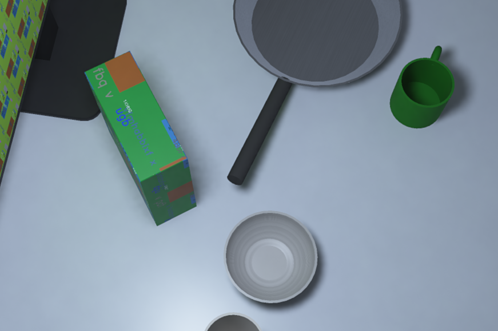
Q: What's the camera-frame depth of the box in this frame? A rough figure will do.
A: 96 cm
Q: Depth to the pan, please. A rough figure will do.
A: 123 cm
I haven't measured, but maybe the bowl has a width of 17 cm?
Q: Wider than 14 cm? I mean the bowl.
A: no
